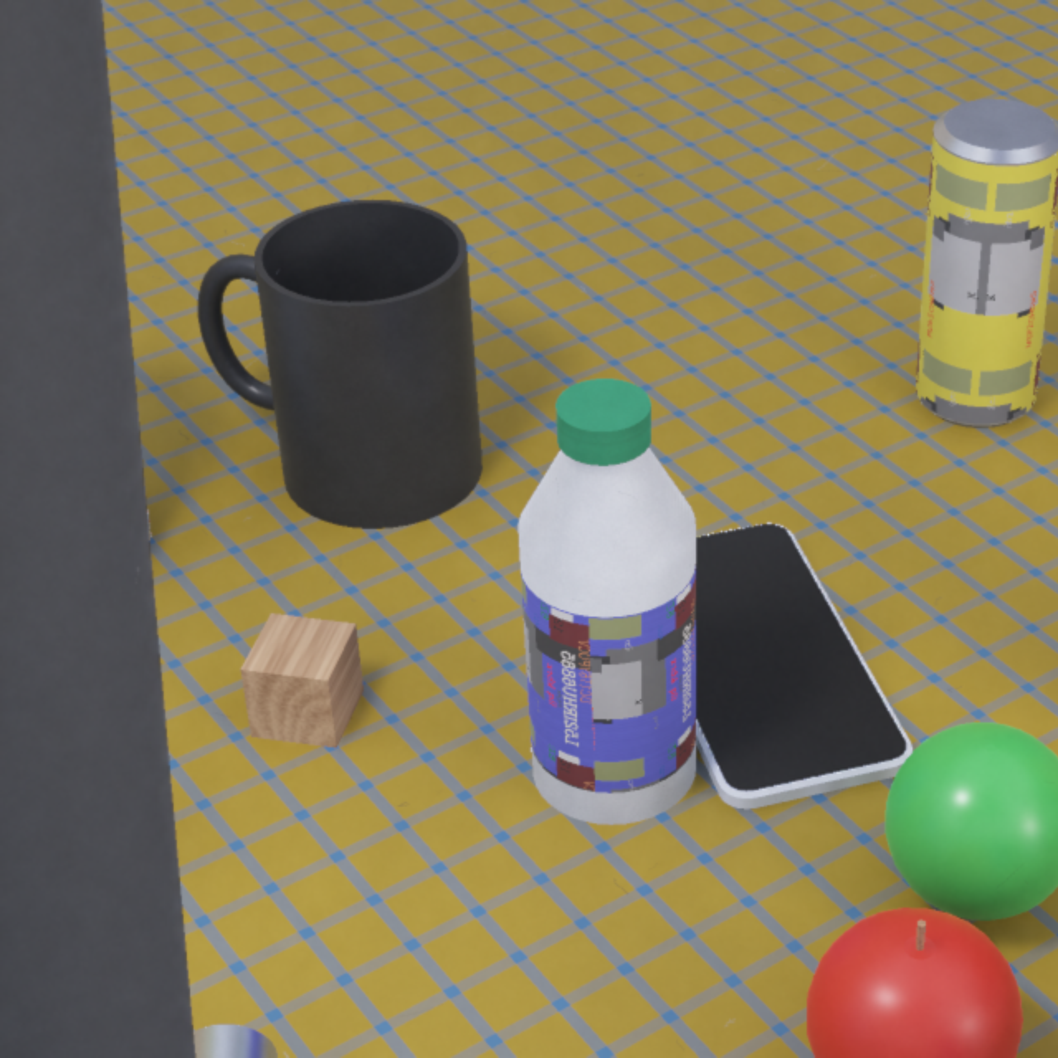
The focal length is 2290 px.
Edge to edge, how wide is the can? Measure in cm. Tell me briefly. The span of the can from edge to edge is 5.1 centimetres.
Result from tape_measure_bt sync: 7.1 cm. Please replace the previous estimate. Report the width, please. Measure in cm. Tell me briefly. The physical width of the can comes out to 7.1 centimetres.
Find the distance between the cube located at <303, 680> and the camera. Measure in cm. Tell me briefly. The depth of the cube located at <303, 680> is 110.9 centimetres.
